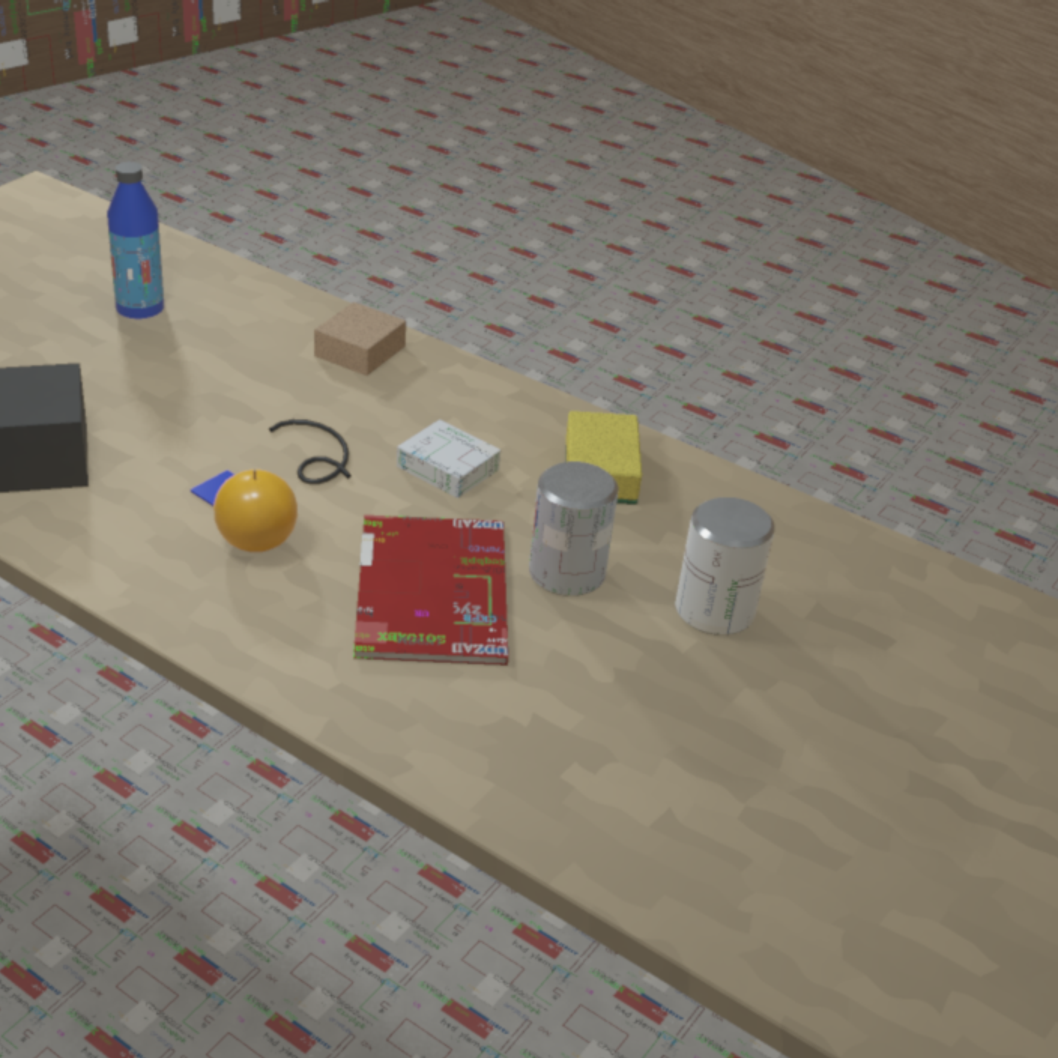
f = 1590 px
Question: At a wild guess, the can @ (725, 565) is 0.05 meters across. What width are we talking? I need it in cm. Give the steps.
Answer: Depth ≈ 143.1 cm
Endpoints: (684, 557), (763, 574)
Apparent size = √((763 - 684)² + (574 - 557)²) = 81 px
Physical size = depth × apparent size / focal length = 143.1 × 81 / 1590 = 7.3 cm
